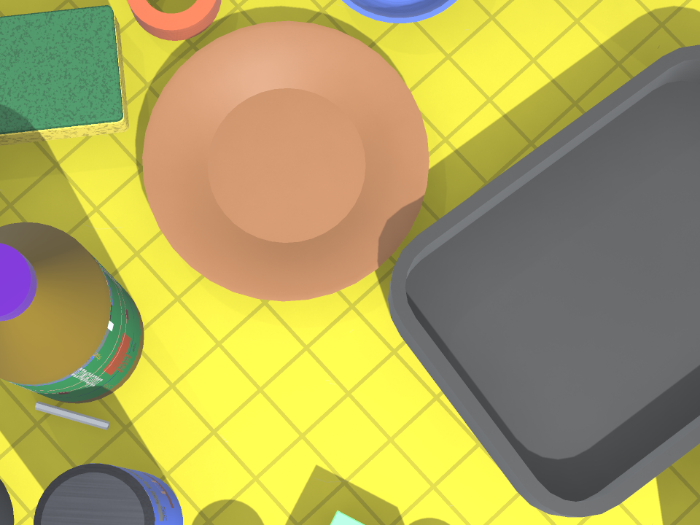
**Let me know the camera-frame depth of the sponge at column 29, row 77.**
0.821 m

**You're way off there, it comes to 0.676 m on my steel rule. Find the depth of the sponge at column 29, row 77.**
0.676 m

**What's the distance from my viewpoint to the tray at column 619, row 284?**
0.686 m

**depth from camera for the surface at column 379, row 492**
0.674 m

